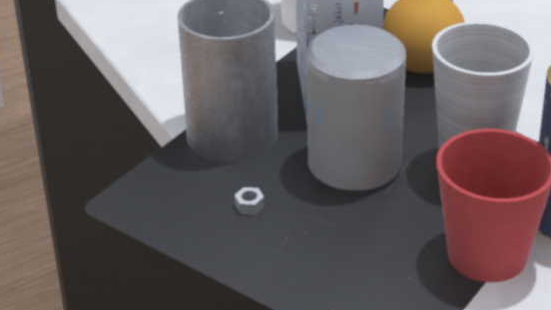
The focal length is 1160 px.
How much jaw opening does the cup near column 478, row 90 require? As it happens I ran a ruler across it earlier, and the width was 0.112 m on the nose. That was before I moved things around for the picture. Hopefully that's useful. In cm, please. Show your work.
Actual span = 11.2 cm (from the question)
Answer: 11.2 cm
